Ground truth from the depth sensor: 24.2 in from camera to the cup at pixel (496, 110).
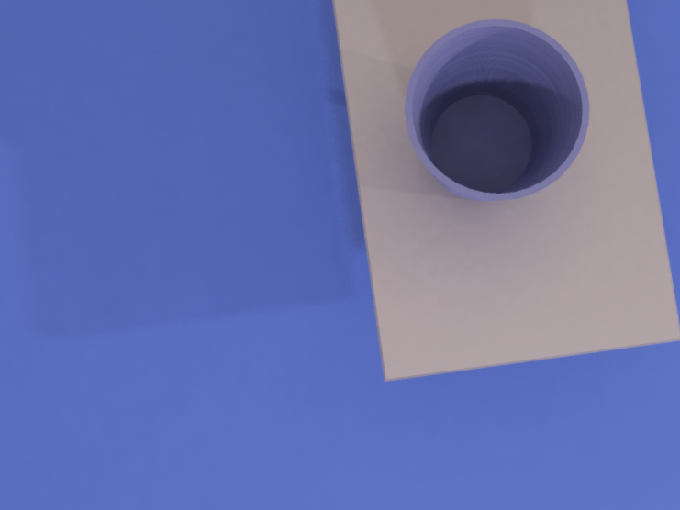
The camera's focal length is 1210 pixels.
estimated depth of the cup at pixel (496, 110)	24.2 in
